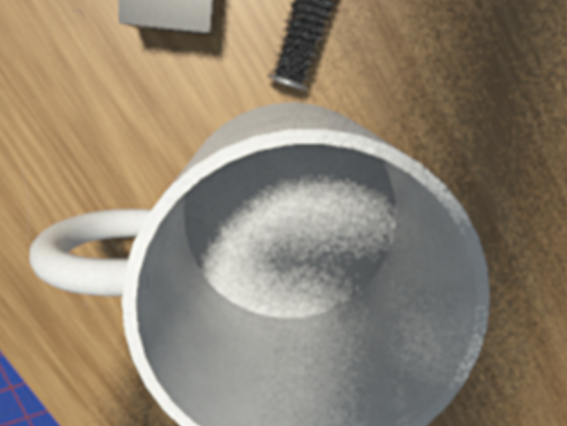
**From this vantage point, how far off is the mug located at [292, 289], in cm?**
24.6 centimeters

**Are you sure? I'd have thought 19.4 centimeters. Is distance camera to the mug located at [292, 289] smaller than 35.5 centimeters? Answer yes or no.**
yes

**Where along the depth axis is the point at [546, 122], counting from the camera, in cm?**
23.8 centimeters

